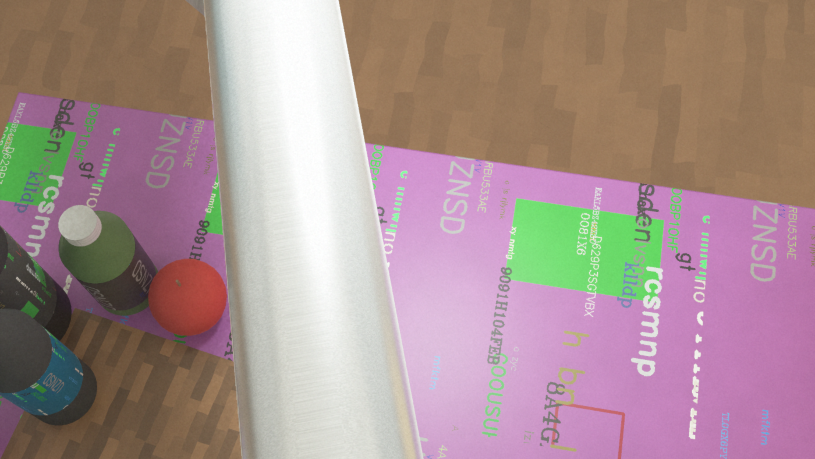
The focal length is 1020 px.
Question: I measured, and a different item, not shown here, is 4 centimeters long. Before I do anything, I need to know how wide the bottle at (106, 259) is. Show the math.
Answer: Distance: about 83.3 cm
Opposite edges: (80, 282), (132, 234)
Size in the image = sqrt((132 - 80)^2 + (282 - 234)^2) = 71 px
True size = distance * size in the image / focal length = 83.3 * 71 / 1020 = 5.8 cm
